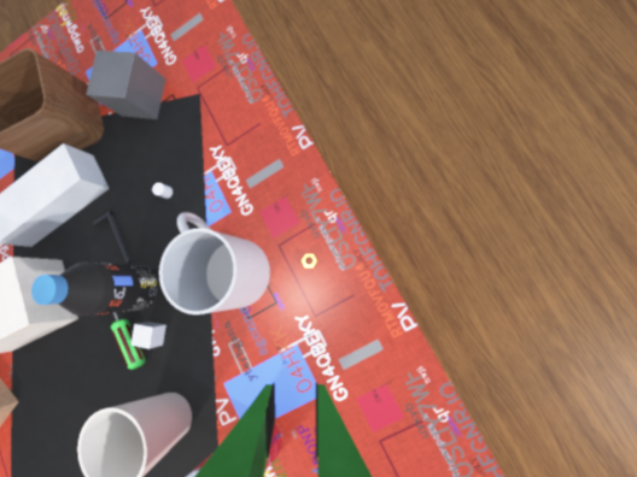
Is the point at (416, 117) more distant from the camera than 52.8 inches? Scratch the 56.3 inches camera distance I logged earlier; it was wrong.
no
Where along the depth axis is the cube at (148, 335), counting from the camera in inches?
17.6 inches
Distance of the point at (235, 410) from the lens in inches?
17.2 inches
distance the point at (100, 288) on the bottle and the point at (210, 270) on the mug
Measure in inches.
4.9 inches
